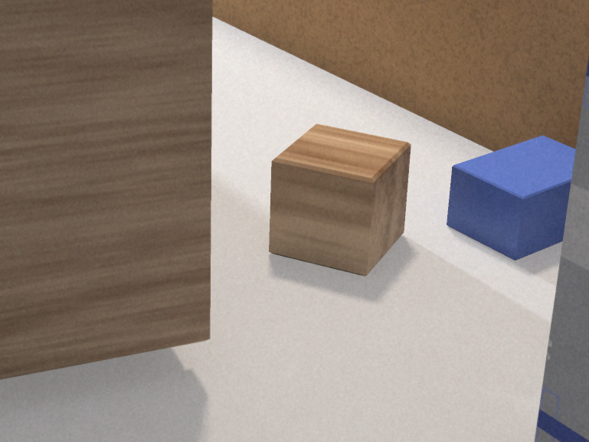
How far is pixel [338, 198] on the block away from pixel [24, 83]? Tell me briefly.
It's about 11.8 cm.
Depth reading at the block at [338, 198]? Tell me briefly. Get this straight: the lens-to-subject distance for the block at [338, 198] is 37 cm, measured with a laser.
The depth is 37 cm.
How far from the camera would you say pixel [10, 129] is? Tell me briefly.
That's 27.8 cm.
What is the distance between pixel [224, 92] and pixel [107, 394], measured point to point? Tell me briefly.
I get 20.8 cm.
